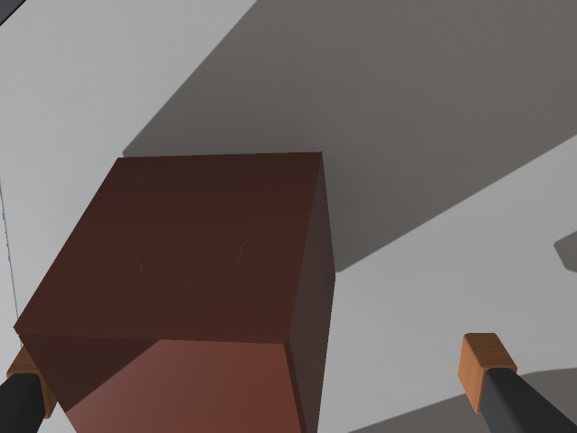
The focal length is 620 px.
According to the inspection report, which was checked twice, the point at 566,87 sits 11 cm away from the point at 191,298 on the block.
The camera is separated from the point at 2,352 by 28 cm.
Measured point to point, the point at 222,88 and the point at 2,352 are 18 cm apart.
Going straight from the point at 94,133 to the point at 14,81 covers 3 cm.
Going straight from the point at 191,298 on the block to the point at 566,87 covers 11 cm.
